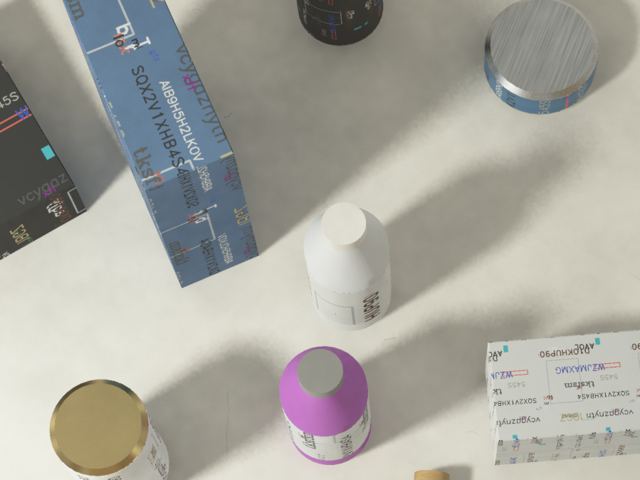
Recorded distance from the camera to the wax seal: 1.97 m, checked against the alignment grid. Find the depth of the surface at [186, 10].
1.55 m.

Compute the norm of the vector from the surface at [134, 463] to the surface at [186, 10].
0.4 m.

